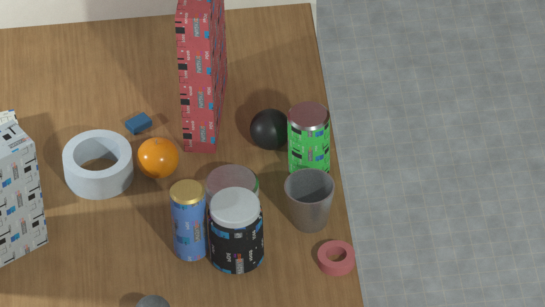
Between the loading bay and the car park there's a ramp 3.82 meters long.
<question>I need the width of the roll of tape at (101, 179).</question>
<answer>0.11 meters</answer>
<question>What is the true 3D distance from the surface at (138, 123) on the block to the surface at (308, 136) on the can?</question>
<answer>0.32 meters</answer>
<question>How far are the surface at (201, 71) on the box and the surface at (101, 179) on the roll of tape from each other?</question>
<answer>0.23 meters</answer>
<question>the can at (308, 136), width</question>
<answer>0.06 meters</answer>
